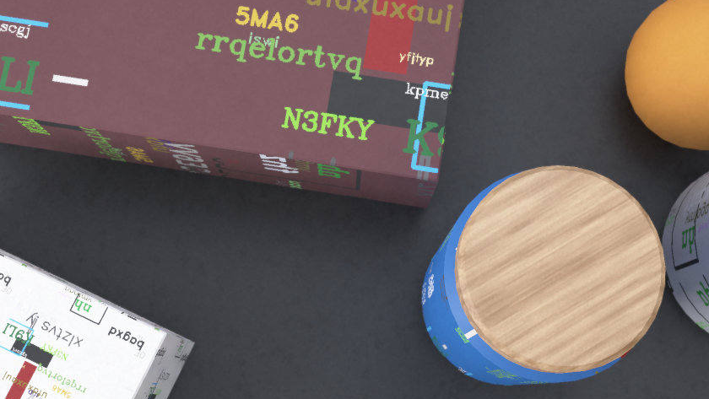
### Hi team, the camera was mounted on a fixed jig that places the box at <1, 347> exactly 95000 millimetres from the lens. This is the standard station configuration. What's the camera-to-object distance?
I think there's been a mix-up: it looks like 385 millimetres, not 95000 millimetres.

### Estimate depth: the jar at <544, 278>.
332 millimetres

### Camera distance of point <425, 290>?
435 millimetres

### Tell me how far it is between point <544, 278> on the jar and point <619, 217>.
33 millimetres

